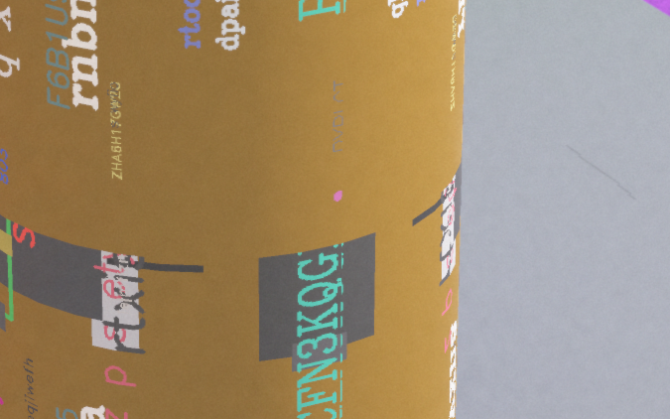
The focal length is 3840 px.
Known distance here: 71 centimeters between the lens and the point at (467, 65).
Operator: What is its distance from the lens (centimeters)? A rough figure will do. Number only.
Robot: 71
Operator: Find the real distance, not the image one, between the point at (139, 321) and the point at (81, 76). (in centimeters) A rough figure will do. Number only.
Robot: 3
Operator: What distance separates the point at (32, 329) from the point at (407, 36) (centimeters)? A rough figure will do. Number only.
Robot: 6
